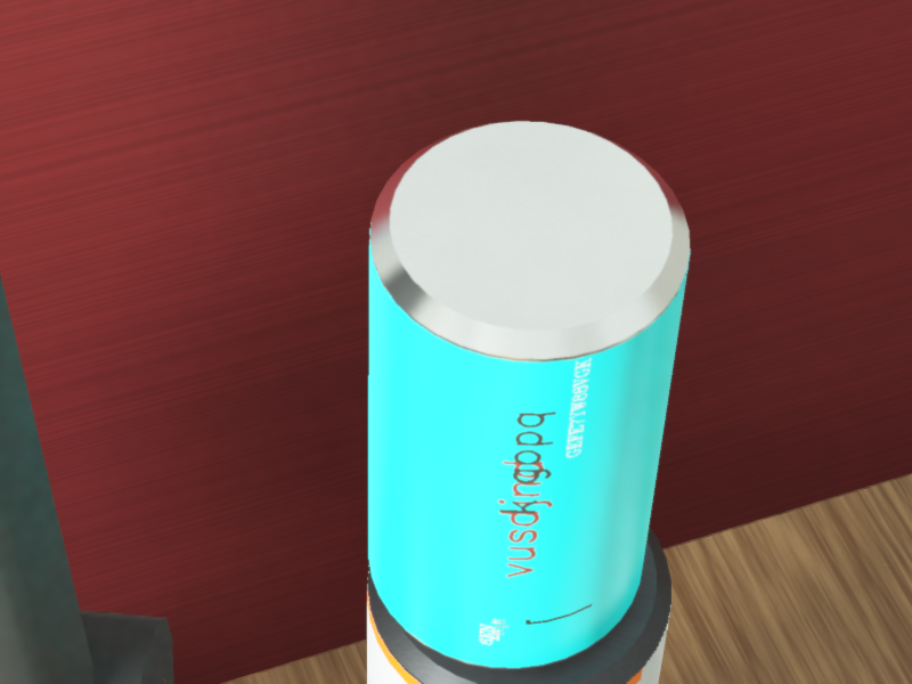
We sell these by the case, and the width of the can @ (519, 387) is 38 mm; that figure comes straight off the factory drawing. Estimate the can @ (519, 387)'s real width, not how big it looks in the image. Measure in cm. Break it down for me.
Real span = 3.8 cm (from the question)
No estimate is needed, so the answer is 3.8 cm.
